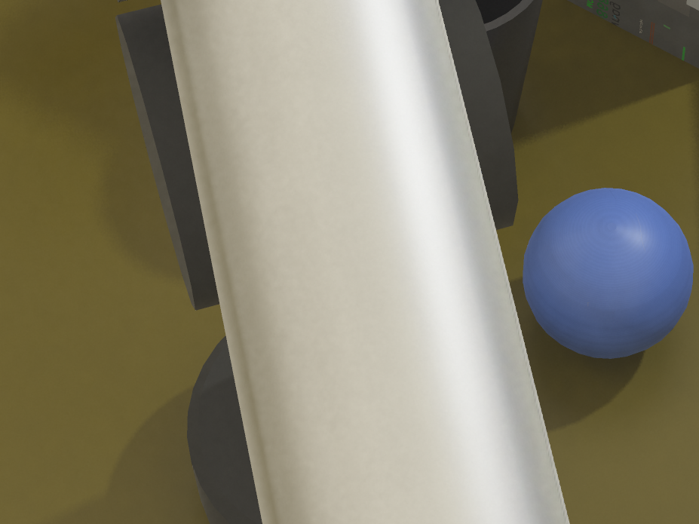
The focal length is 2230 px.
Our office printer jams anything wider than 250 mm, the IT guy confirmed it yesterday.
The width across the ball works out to 55 mm.
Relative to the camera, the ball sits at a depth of 714 mm.
